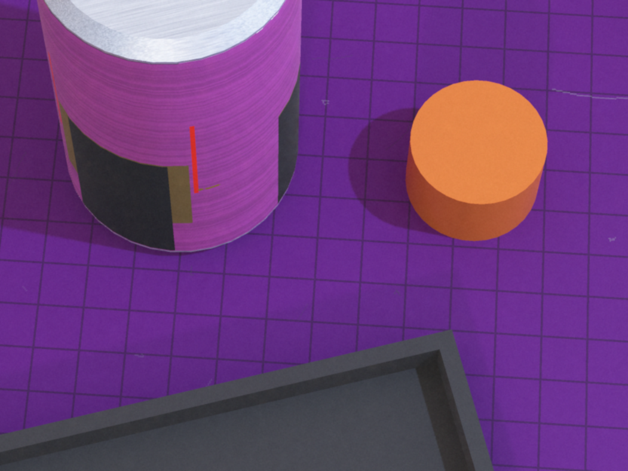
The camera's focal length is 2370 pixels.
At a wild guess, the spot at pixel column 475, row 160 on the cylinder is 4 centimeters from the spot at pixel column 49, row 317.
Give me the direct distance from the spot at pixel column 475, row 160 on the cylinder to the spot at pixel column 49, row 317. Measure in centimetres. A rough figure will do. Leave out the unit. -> 13
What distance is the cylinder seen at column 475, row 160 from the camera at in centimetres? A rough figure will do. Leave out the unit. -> 65
